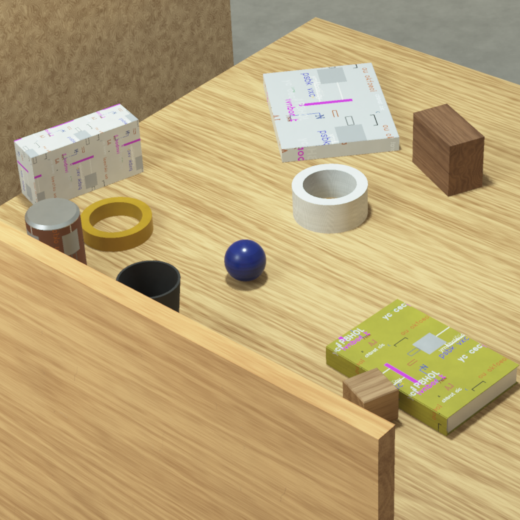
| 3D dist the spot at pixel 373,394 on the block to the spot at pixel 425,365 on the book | 0.1 m |
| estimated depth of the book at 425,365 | 1.8 m |
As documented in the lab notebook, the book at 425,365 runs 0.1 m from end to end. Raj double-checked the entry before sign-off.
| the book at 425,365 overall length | 0.1 m |
